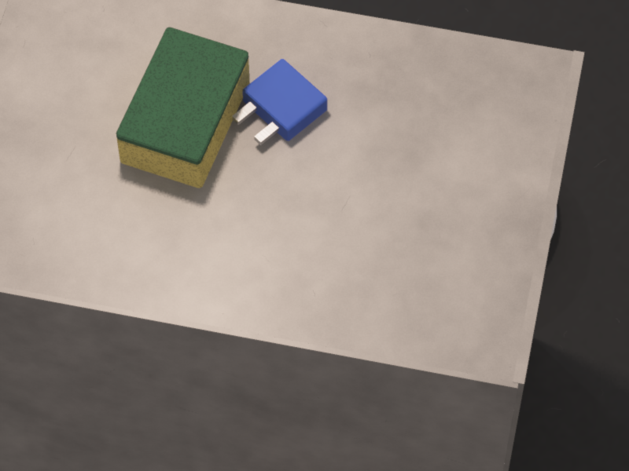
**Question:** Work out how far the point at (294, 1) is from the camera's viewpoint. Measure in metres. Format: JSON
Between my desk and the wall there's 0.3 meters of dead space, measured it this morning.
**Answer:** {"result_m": 2.19}

